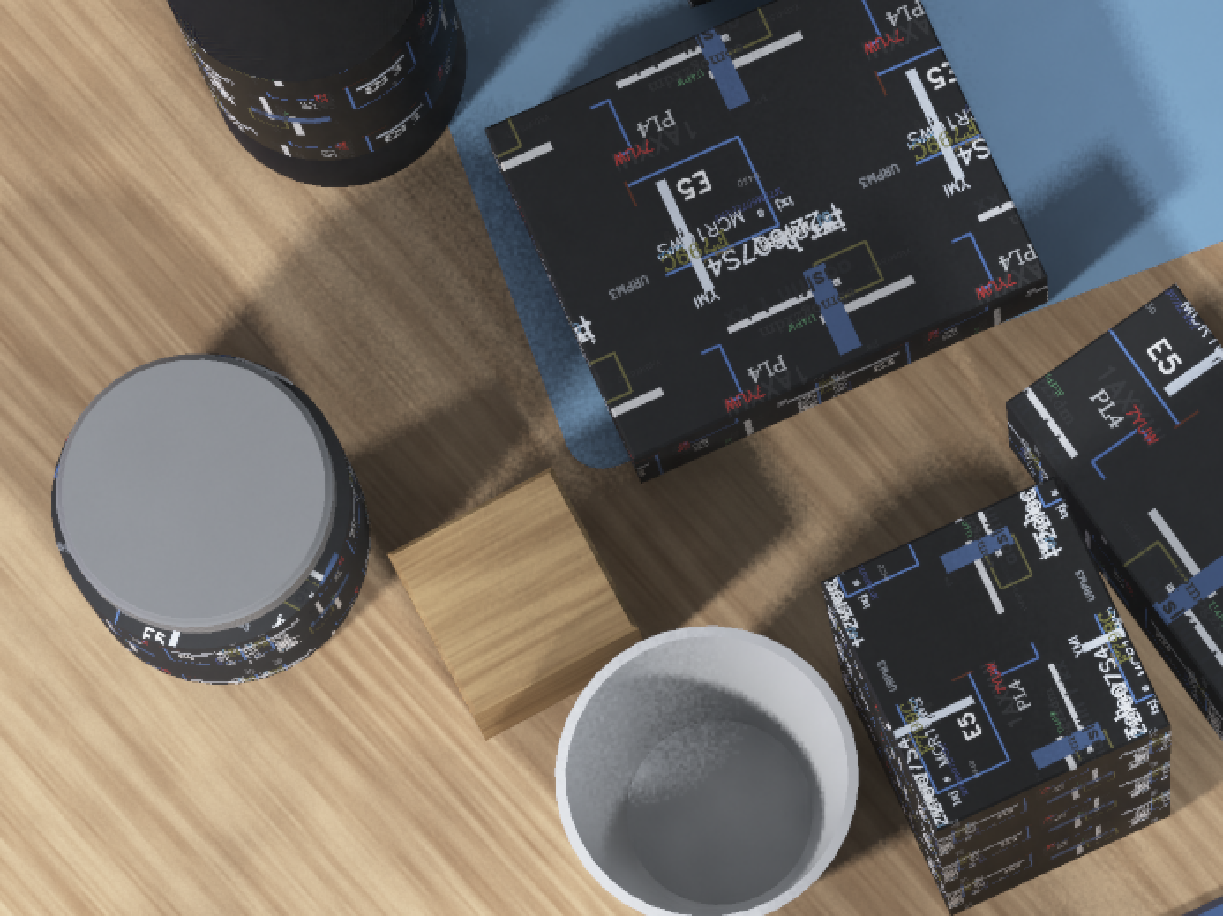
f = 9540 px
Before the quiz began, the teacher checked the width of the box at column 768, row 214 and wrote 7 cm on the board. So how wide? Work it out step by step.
Actual size ~ 7.0 cm (your figure)
Answer: 7.0 cm
